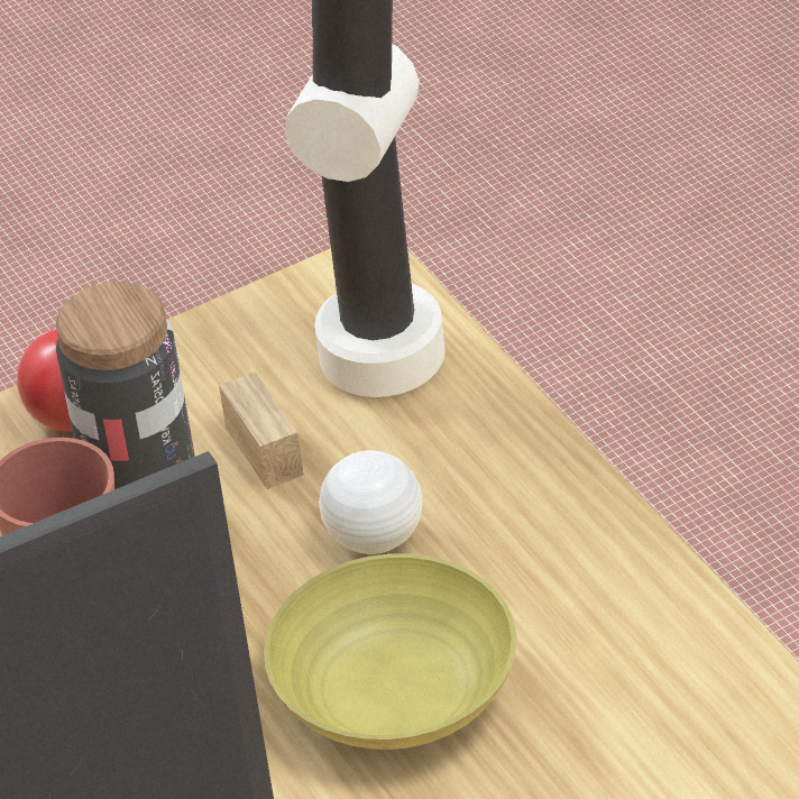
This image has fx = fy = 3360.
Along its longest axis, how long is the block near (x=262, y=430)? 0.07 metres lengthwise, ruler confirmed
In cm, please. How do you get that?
Actual span = 7.0 cm (given)
There's nothing to calculate: the length is 7.0 cm.
